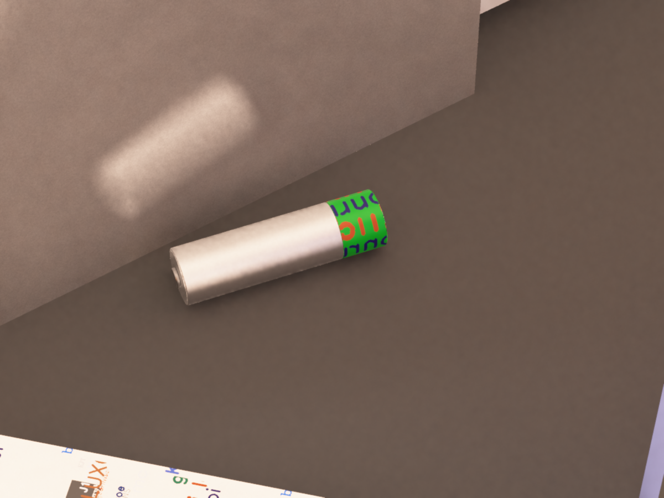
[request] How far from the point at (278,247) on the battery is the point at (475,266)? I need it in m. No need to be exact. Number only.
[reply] 0.06
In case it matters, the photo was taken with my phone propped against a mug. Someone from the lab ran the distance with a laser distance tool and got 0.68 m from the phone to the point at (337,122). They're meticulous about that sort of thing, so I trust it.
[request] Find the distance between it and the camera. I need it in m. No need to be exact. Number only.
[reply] 0.68
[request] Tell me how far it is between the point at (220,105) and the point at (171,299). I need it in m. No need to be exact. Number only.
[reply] 0.07
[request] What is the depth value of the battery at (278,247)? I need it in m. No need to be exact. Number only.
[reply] 0.65
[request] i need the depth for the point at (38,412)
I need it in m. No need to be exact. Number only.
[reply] 0.63
